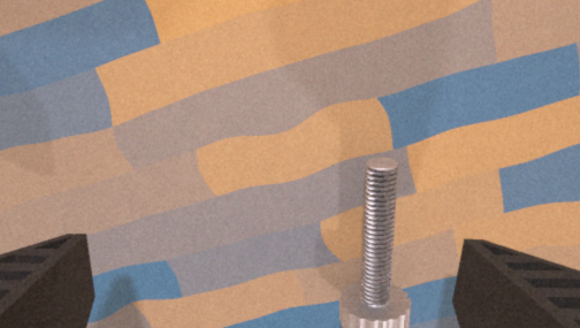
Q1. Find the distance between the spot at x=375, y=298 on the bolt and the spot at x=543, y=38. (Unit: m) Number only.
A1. 0.057

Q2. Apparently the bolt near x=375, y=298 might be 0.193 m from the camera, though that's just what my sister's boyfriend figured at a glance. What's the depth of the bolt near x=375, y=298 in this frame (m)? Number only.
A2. 0.117

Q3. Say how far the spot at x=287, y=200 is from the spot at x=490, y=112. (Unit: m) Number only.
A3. 0.042

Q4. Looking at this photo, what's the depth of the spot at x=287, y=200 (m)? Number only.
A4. 0.119

